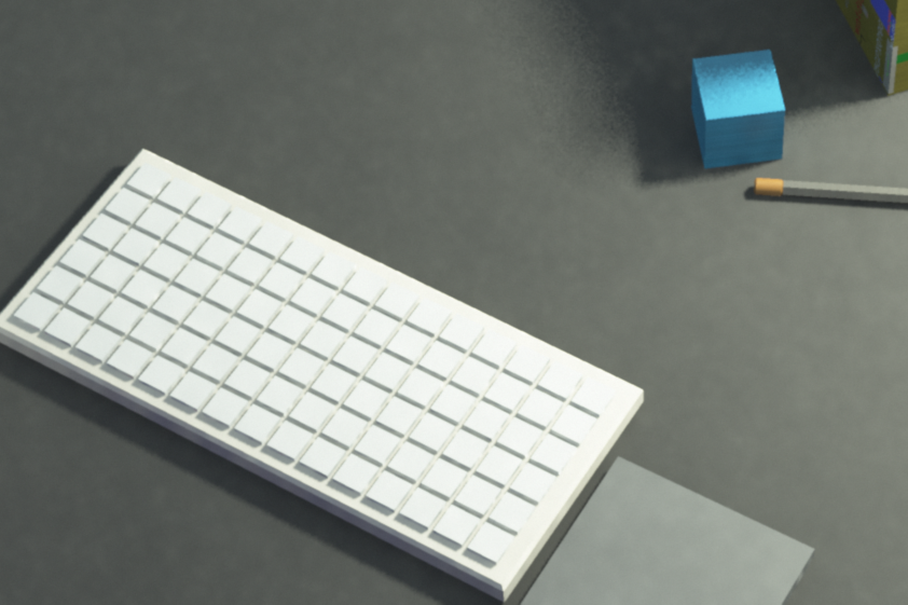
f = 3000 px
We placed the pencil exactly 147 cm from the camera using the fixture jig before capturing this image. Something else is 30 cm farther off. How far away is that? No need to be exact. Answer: 177 cm
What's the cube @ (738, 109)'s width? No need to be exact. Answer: about 4 cm
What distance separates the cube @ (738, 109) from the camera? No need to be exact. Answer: about 146 cm
